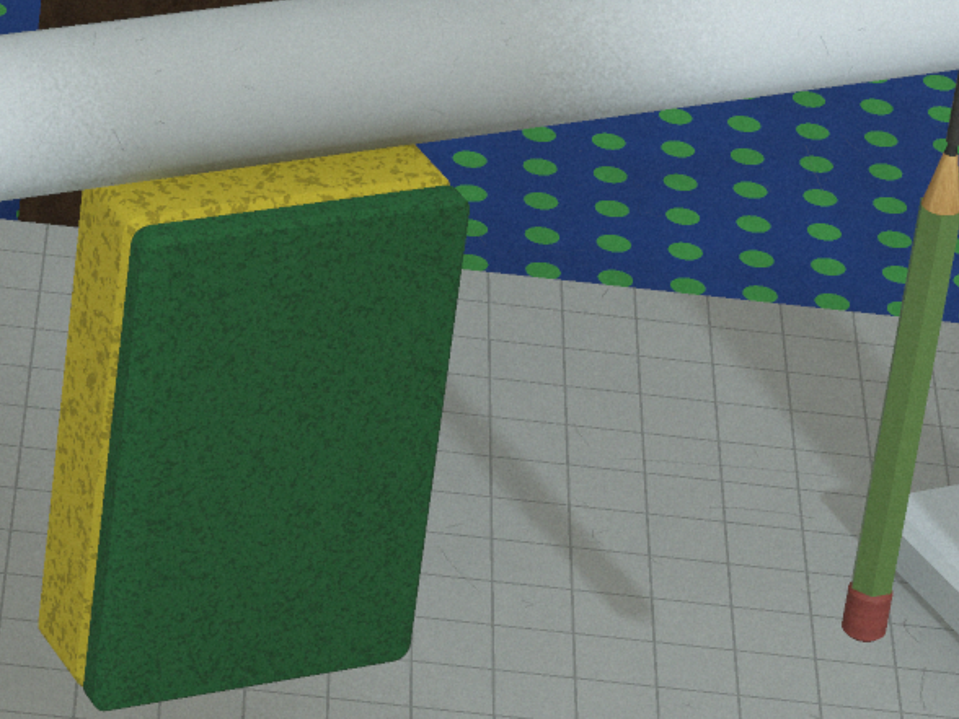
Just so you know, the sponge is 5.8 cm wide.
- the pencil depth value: 99.9 cm
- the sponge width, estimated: 5.8 cm
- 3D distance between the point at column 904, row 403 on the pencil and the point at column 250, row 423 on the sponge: 13.8 cm
